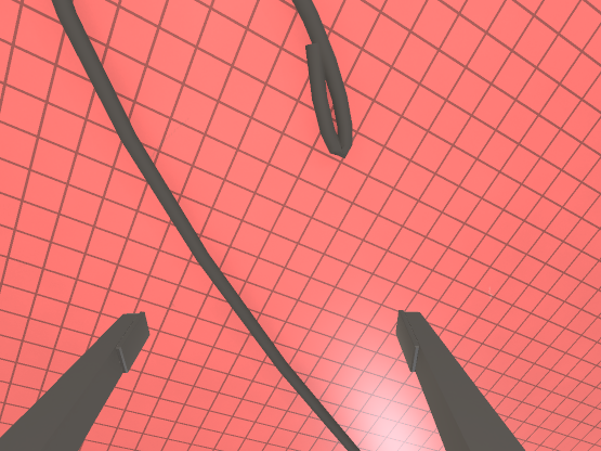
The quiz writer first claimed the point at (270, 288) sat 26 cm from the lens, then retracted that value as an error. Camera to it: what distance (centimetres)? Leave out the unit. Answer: 18.2
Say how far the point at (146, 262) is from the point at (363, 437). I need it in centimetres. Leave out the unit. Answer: 19.1
